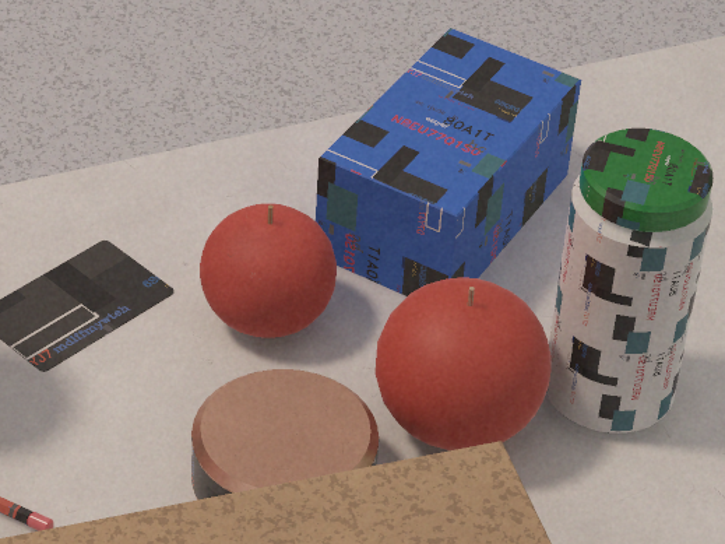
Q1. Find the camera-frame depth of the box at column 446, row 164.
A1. 1132 millimetres.

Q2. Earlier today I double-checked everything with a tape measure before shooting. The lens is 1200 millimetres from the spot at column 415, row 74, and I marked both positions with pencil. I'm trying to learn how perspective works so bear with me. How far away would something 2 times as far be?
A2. 2400 millimetres.

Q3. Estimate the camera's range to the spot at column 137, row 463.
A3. 1074 millimetres.

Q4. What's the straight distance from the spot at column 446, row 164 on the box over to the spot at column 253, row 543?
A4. 275 millimetres.

